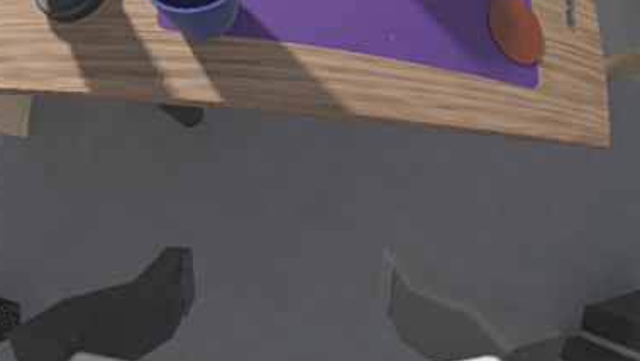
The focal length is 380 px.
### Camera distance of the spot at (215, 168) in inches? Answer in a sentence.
The spot at (215, 168) is at a depth of 46.1 inches.

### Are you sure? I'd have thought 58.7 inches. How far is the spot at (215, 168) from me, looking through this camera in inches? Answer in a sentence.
The camera sees the spot at (215, 168) at a depth of 46.1 inches.

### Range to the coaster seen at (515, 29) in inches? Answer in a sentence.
The depth of the coaster seen at (515, 29) is 15.4 inches.

